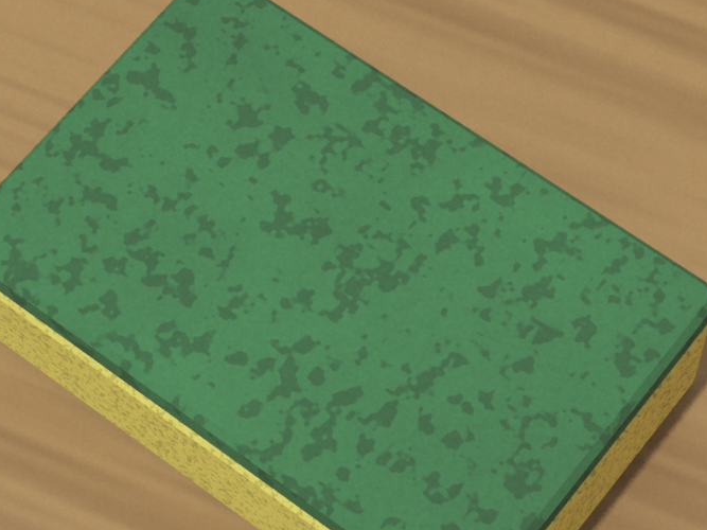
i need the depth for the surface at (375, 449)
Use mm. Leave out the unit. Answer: 320
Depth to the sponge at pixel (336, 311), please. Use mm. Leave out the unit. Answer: 328
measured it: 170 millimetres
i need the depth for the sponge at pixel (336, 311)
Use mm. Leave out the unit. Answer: 170
